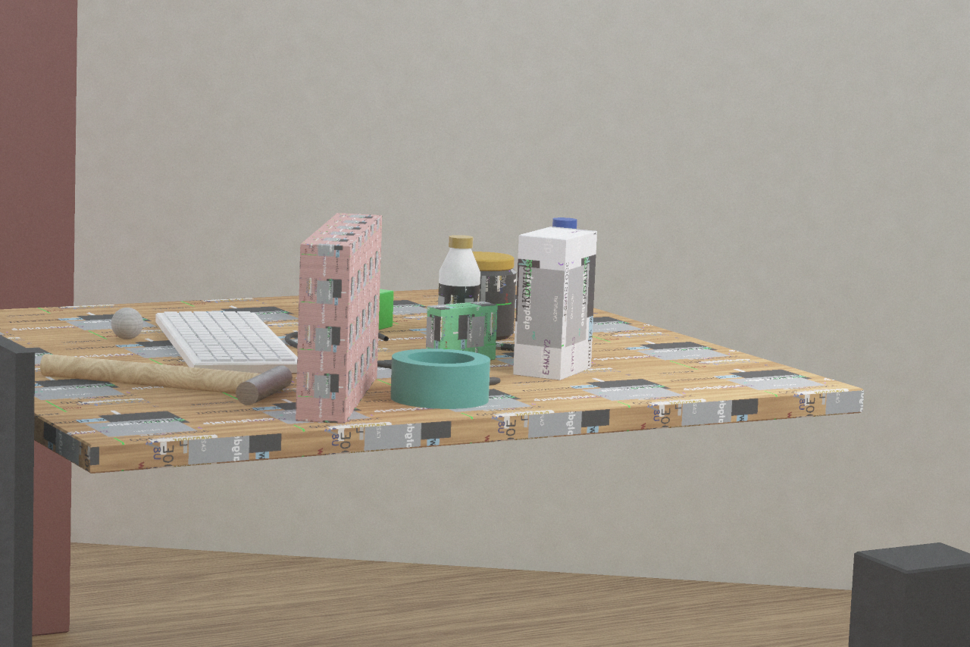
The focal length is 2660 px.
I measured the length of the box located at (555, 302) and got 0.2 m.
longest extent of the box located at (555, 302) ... 0.2 m
